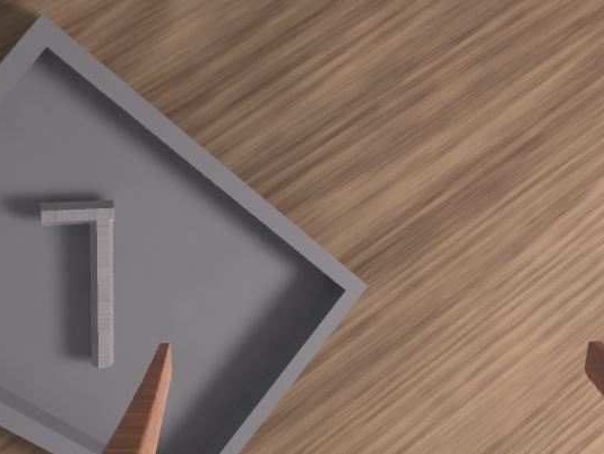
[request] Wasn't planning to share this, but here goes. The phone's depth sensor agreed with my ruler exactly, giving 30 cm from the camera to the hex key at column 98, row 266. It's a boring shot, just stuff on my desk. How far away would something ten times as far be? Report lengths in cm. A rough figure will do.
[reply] It works out to 300 cm.
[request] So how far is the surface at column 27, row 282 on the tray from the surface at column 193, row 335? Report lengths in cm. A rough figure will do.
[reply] 8 cm
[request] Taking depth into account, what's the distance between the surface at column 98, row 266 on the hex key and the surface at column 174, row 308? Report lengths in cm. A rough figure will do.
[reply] Straight line: 5 cm.
